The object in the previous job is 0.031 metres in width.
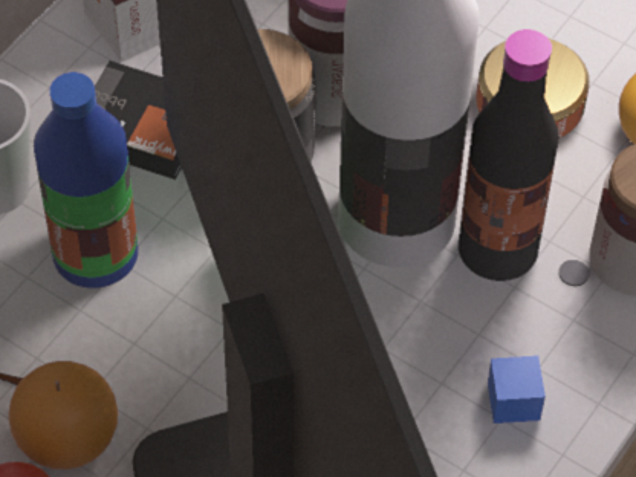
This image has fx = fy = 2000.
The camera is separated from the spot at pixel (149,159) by 1.507 metres.
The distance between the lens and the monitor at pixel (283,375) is 1.097 metres.
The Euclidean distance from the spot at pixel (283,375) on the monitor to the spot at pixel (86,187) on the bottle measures 0.315 metres.
